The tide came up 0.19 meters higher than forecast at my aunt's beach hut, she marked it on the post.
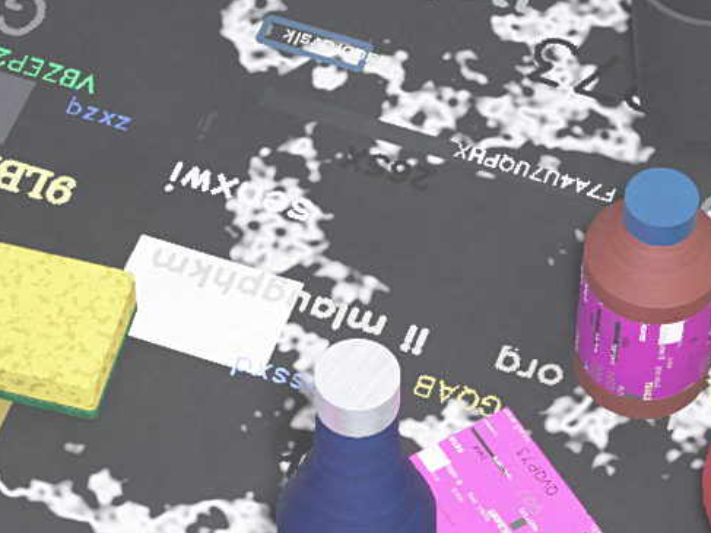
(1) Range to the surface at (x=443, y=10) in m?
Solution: 1.6 meters.
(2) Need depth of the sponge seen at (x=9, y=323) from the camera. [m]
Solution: 1.46 meters.
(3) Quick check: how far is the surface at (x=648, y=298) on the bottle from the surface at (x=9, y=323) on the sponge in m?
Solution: 0.27 meters.
